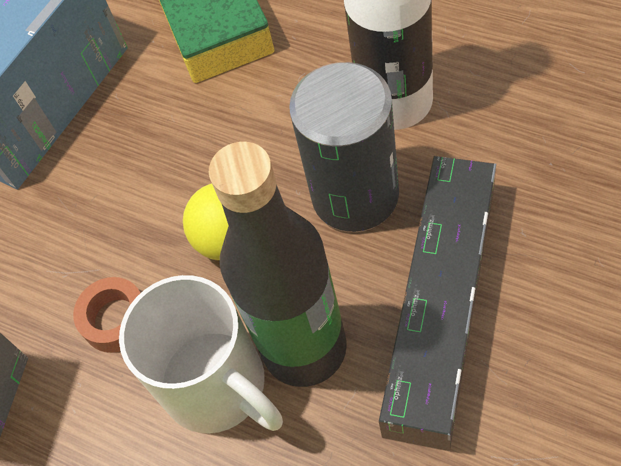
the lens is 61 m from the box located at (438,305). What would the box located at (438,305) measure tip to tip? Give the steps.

61 m can't be right, so I'll go by the picture.
Distance ≈ 61.2 cm
Endpoints: (412, 443), (461, 159)
Span in pixels = √((461 - 412)² + (443 - 159)²) = 288 px
Focal length ≈ 910 px
True span = distance × span in pixels / focal length = 61.2 × 288 / 910 = 19.4 cm
